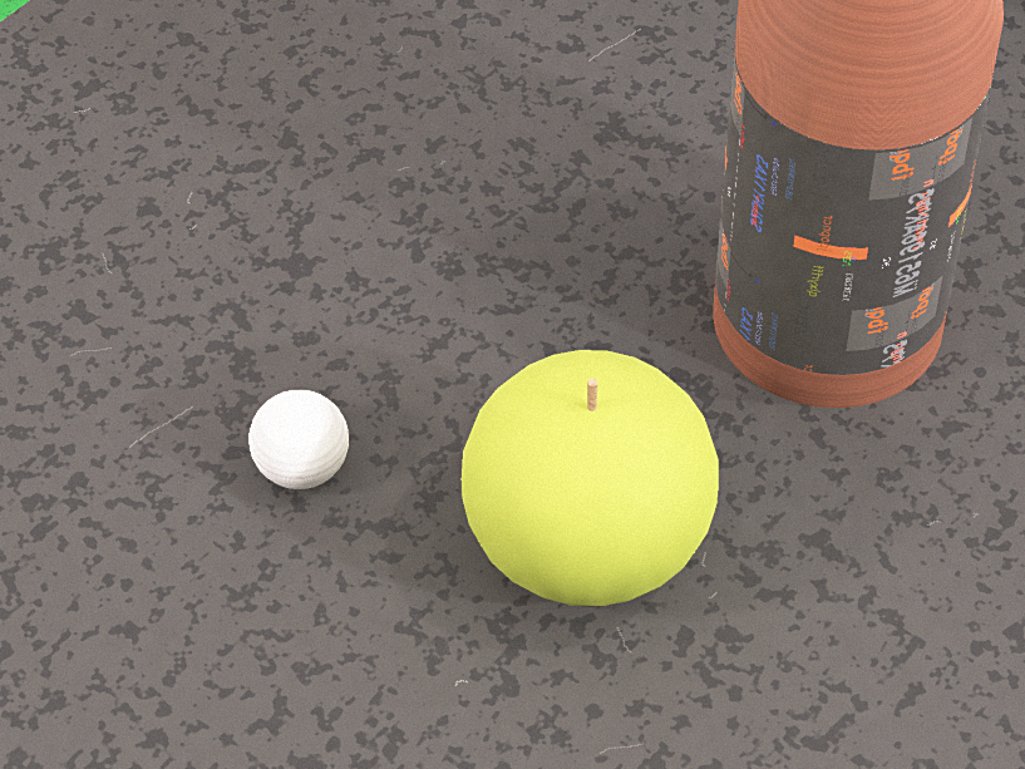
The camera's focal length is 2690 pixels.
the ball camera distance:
0.695 m
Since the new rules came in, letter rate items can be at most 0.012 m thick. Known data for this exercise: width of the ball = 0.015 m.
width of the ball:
0.015 m
